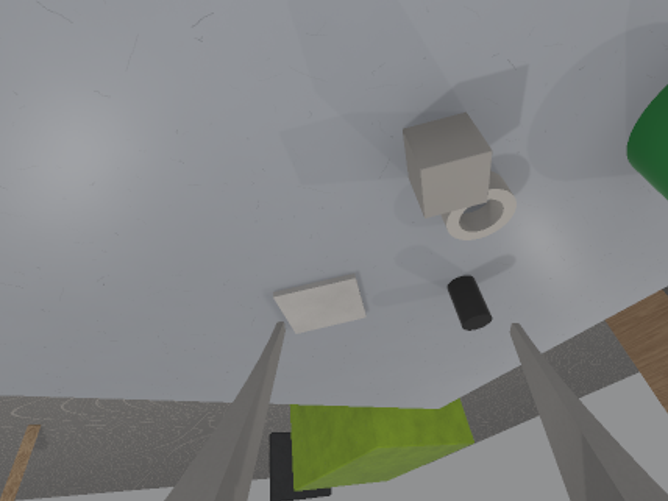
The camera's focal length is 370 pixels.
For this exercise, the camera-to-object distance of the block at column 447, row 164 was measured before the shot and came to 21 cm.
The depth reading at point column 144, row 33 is 18 cm.
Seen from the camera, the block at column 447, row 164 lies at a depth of 21 cm.
